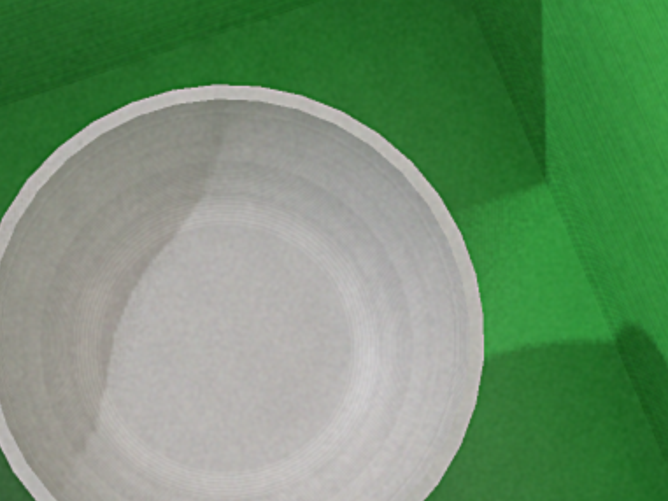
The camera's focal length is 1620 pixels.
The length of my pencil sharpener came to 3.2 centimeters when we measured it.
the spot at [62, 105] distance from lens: 42.9 centimeters
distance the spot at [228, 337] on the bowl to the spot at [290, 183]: 3.5 centimeters
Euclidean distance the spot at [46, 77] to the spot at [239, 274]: 10.7 centimeters
